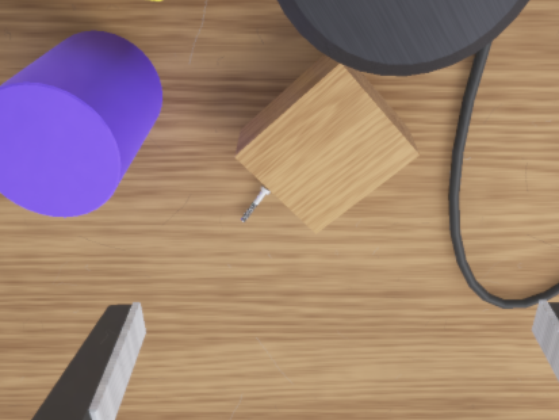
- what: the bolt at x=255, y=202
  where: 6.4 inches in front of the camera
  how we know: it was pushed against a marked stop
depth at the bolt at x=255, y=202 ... 6.4 inches
